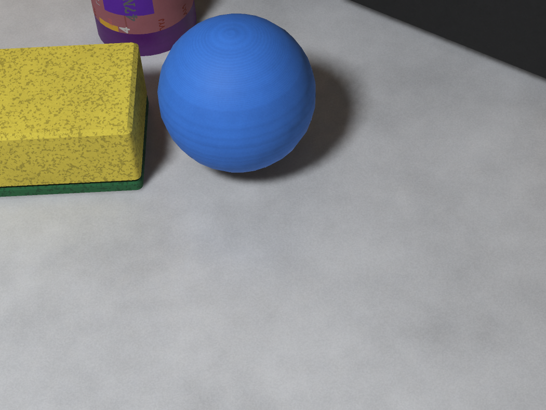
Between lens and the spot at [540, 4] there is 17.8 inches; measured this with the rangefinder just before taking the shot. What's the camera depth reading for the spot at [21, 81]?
approximately 17.9 inches
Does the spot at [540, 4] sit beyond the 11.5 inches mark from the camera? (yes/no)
yes
